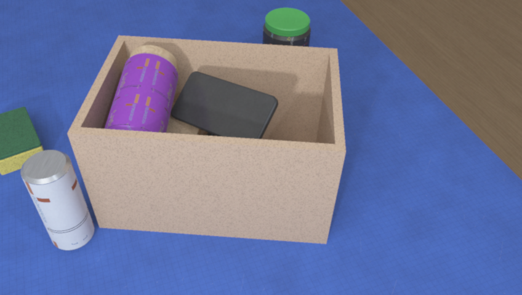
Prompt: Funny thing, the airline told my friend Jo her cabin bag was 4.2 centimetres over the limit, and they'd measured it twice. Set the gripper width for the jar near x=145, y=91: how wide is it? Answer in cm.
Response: 6.7

